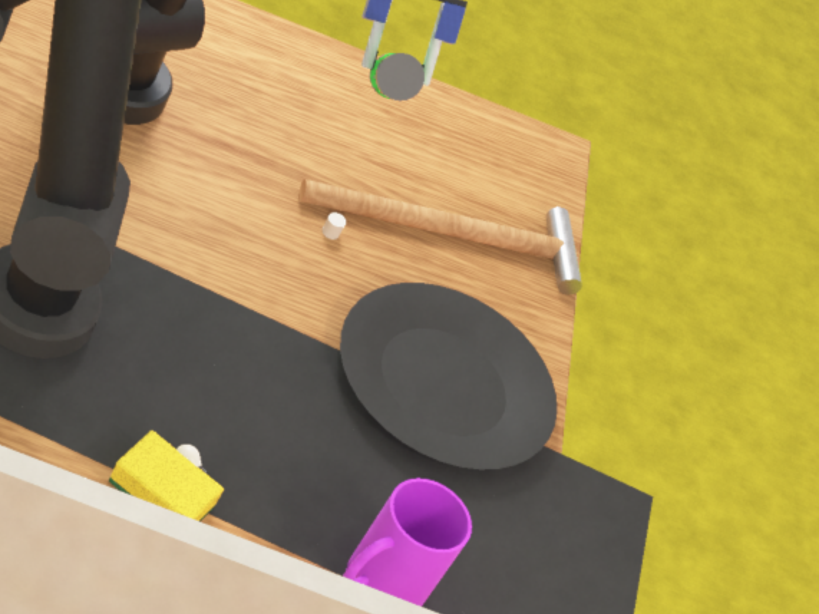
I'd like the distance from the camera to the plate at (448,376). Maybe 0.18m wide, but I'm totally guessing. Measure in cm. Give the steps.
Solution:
Actual size ≈ 24.1 cm
Opposite edges: (350, 310), (547, 441)
Size in pixels = sqrt((547 - 350)^2 + (441 - 310)^2) = 237 px
Focal length ≈ 2080 px
Distance from the camera = focal length * actual size / size in pixels = 2080 * 24.1 / 237 = 211.5 cm
